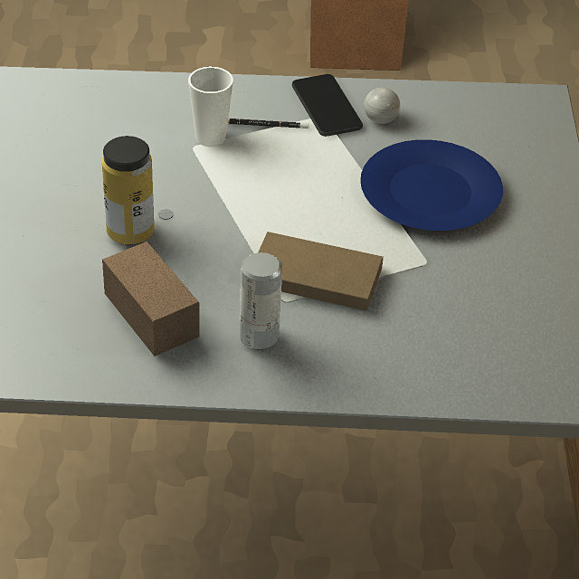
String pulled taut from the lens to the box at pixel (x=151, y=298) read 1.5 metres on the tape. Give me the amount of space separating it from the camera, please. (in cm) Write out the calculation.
Depth ≈ 150.0 cm (as stated)
Answer: 150.0 cm
